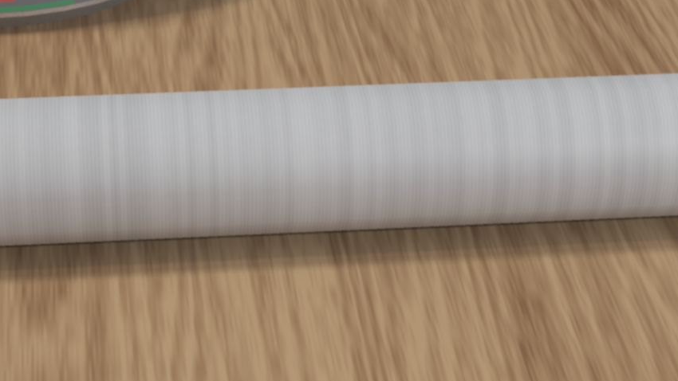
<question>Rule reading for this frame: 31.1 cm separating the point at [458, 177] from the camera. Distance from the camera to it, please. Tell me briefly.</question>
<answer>The point at [458, 177] is at a depth of 31.1 cm.</answer>
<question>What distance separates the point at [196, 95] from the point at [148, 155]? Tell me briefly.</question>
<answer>Measured in 3D, the distance from the point at [196, 95] to the point at [148, 155] is 1.2 cm.</answer>
